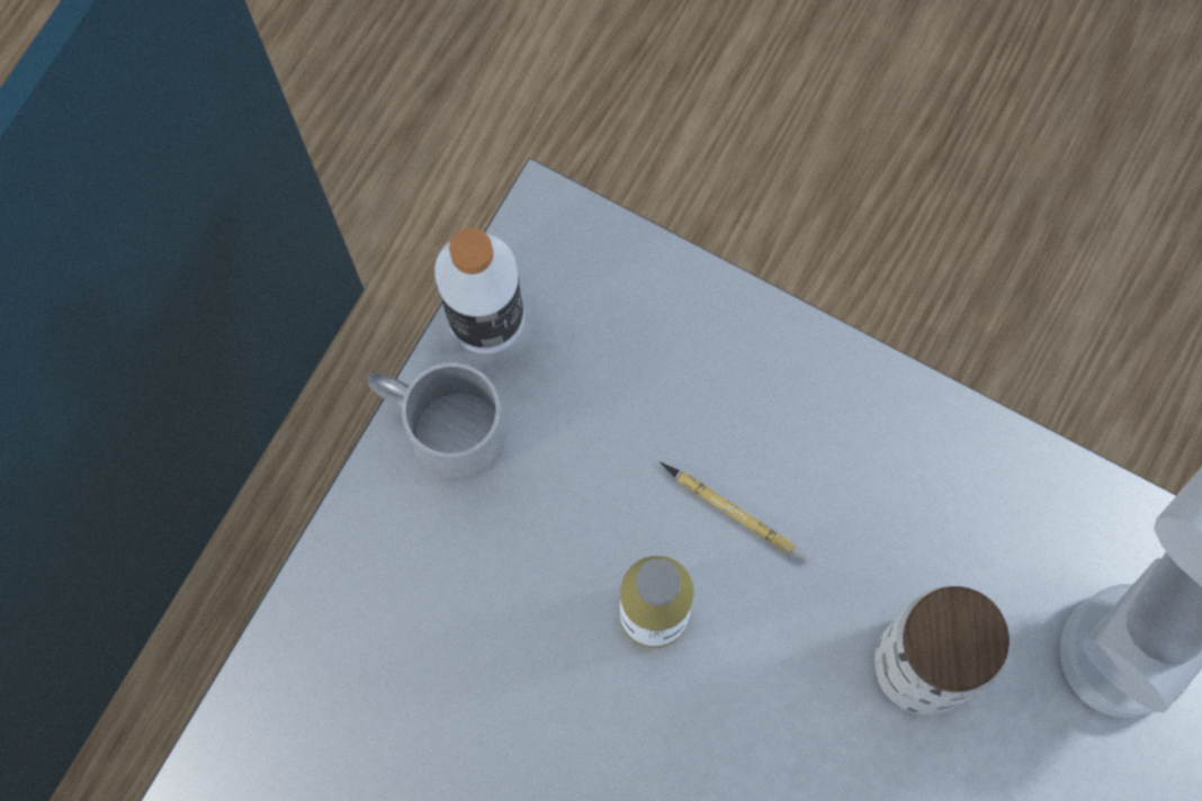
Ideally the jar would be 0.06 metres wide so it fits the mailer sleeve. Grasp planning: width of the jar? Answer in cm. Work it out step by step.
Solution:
Distance from the camera ~ 127.7 cm
Opposite edges: (902, 611), (981, 690)
Size in the image = sqrt((981 - 902)**2 + (690 - 611)**2) = 112 px
Focal length ~ 1880 px
Actual size = distance from the camera * size in the image / focal length = 127.7 * 112 / 1880 = 7.6 cm
